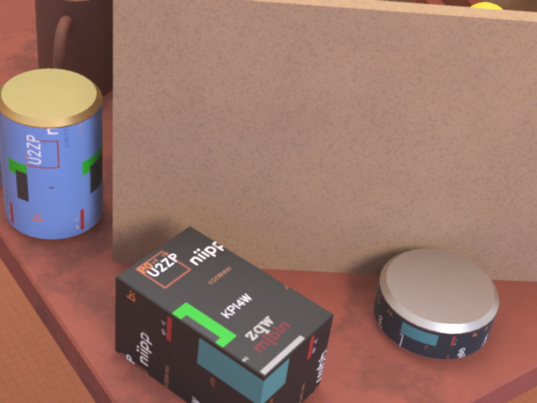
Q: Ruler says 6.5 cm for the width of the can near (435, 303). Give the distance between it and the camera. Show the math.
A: Actual size = 6.5 cm (your figure)
Endpoints: (378, 285), (492, 323)
Apparent size = √((492 - 378)² + (323 - 285)²) = 120 px
Focal length ≈ 970 px
Depth = focal length × actual size / apparent size = 970 × 6.5 / 120 = 52.5 cm
